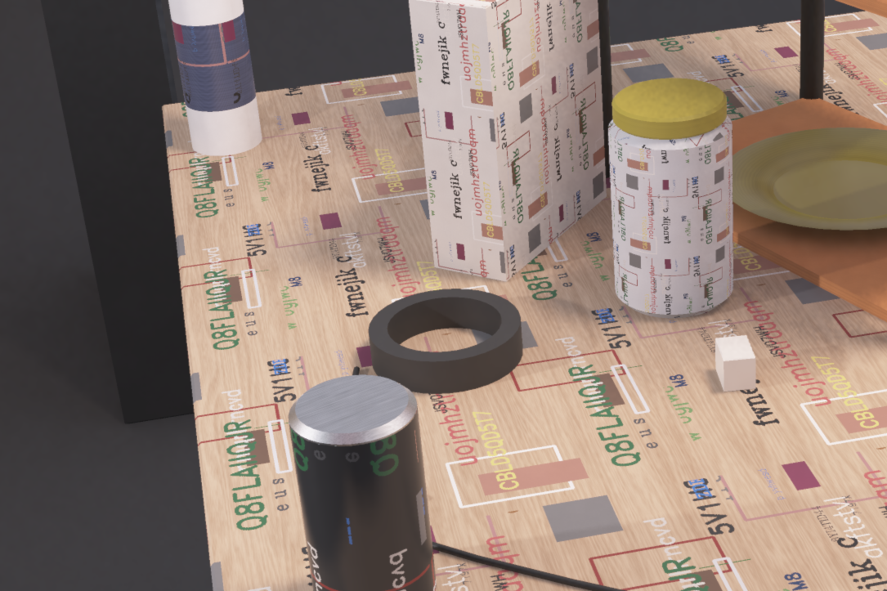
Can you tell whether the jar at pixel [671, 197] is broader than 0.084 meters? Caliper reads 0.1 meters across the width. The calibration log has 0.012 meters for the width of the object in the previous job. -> yes
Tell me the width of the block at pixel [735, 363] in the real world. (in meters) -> 0.032 meters
